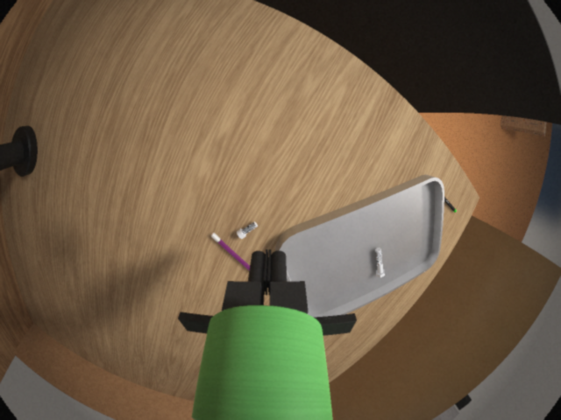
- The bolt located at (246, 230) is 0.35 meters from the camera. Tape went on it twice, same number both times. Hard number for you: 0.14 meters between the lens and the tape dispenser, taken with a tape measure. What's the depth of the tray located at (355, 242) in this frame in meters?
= 0.408
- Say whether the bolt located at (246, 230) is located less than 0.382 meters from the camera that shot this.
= yes
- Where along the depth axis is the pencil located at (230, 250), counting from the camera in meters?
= 0.363
